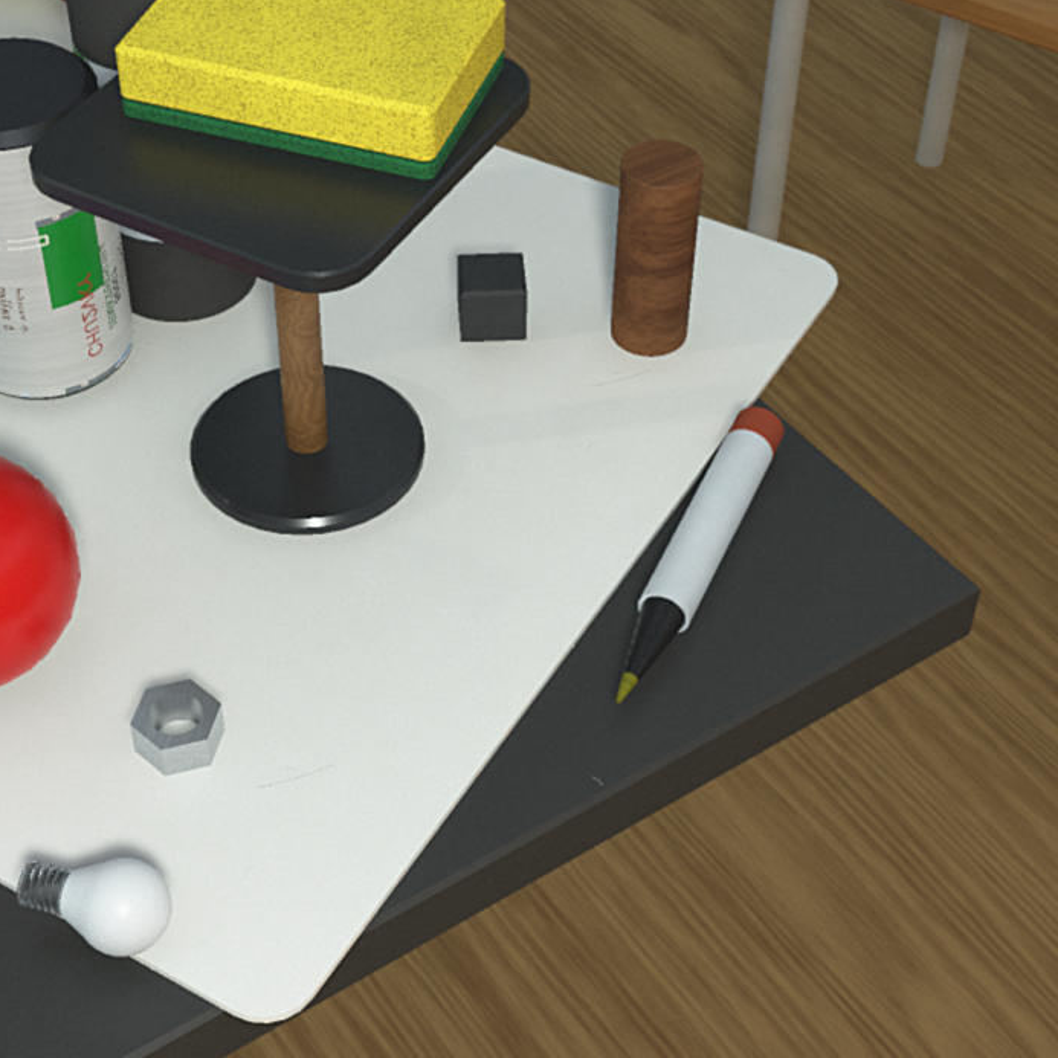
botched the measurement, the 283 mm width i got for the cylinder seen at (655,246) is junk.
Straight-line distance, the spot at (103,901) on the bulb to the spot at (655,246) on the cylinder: 317 mm.
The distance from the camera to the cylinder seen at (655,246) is 760 mm.
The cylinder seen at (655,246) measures 29 mm across.
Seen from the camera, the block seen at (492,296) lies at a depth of 789 mm.
